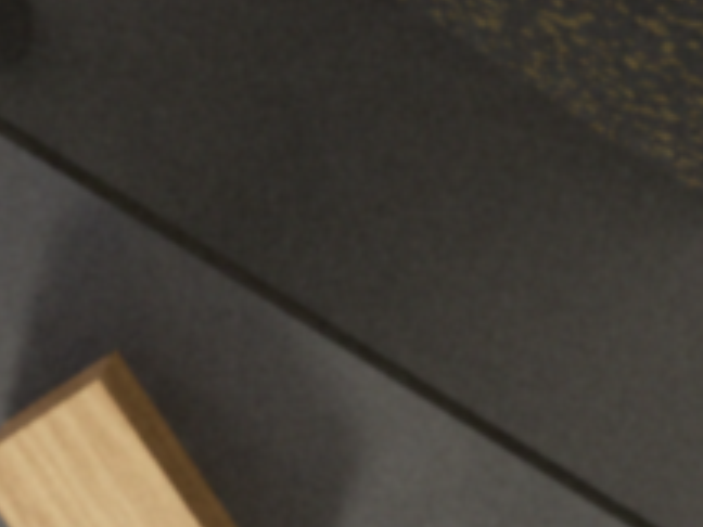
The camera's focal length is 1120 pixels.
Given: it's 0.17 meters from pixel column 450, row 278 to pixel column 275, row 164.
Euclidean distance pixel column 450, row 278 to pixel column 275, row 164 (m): 0.17
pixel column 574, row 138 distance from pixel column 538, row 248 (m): 0.09
